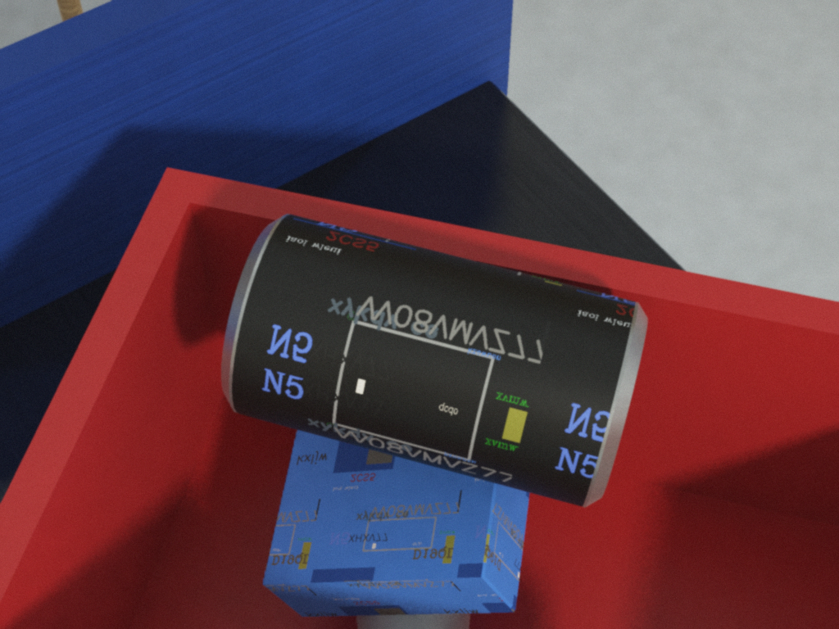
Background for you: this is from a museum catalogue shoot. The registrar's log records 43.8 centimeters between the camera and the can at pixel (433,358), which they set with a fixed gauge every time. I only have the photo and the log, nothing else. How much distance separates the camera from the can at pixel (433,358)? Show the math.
Depth ≈ 43.8 cm (given)
No estimate is needed, so the answer is 43.8 cm.
